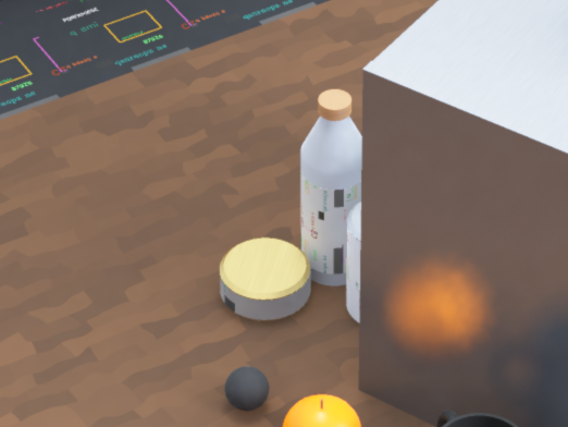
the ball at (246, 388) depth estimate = 2.29 m
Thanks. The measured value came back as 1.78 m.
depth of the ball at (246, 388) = 1.78 m
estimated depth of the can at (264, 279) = 1.86 m
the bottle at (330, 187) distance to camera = 1.84 m
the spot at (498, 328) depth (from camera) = 1.69 m
